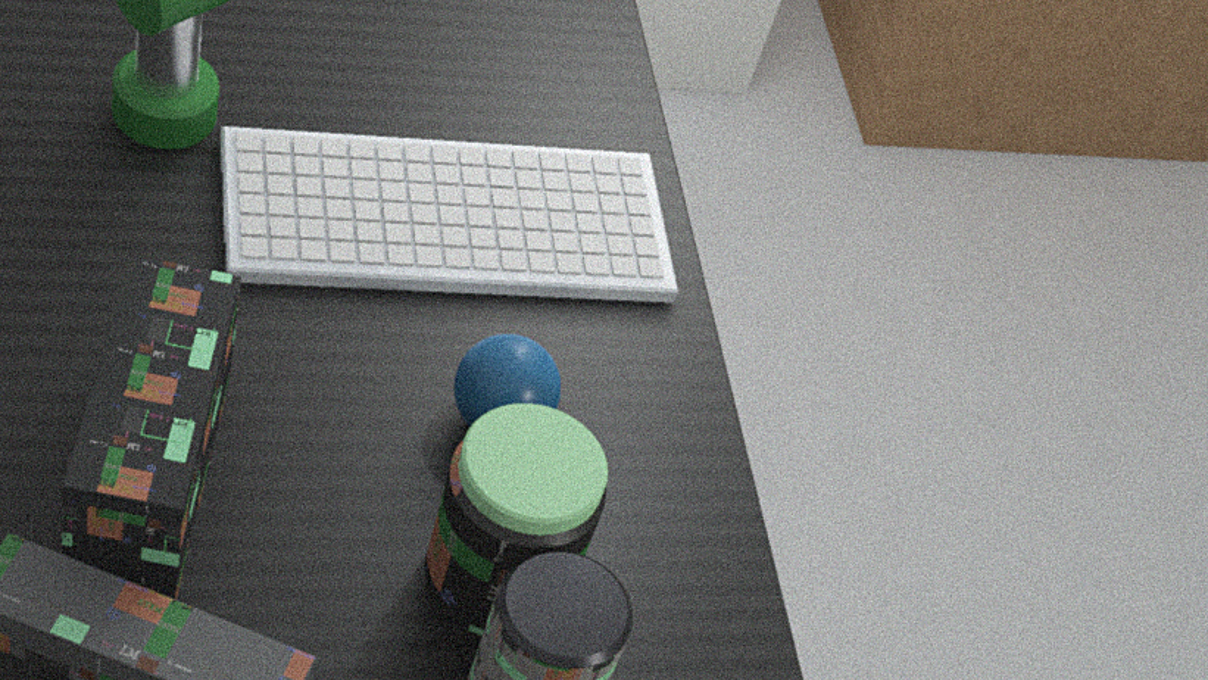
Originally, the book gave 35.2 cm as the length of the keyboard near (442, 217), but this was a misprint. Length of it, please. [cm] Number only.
29.9
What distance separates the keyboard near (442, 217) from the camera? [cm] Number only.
128.5
